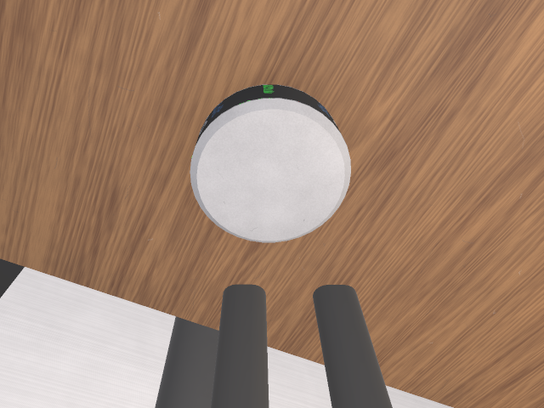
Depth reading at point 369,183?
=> 244 millimetres
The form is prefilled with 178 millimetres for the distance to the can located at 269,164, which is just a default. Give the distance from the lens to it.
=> 196 millimetres
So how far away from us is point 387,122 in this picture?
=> 224 millimetres
